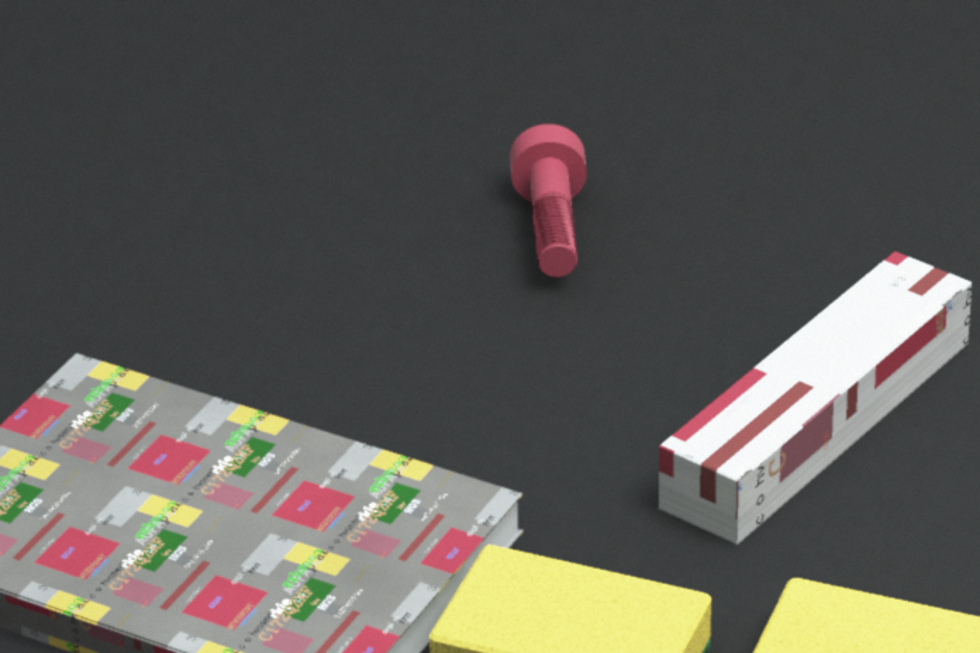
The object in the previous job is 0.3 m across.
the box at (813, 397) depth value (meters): 1.77
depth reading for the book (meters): 1.71
